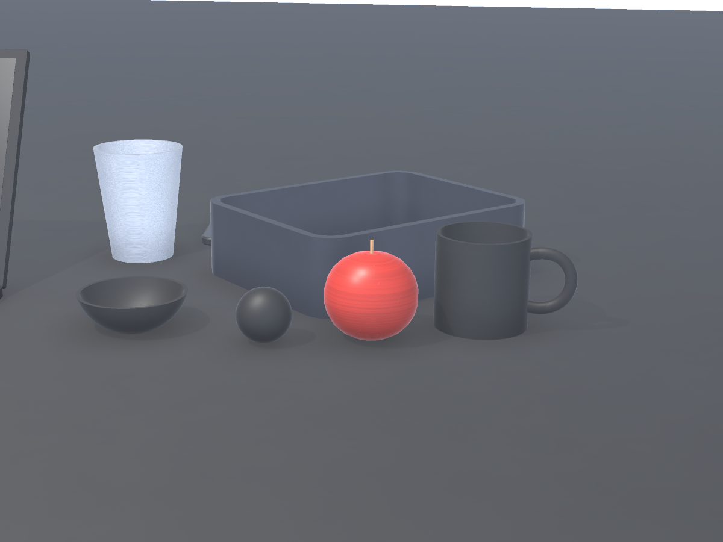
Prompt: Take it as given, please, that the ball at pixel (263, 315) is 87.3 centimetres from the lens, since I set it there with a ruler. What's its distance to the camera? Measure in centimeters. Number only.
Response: 87.3

